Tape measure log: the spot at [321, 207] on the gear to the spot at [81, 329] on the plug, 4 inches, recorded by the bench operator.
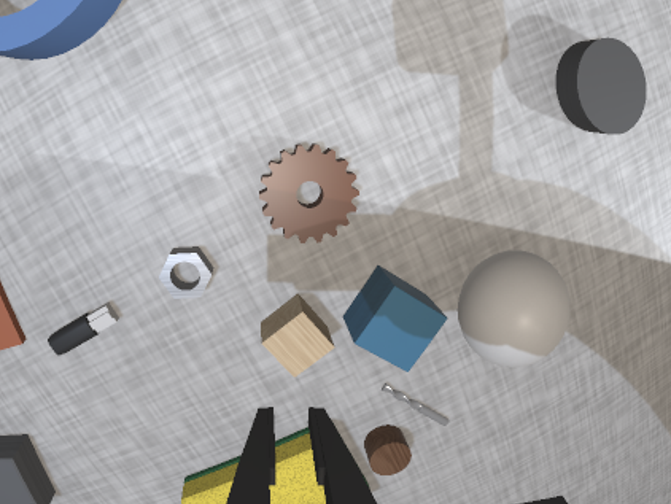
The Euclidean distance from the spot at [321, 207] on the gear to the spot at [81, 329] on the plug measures 4 inches.
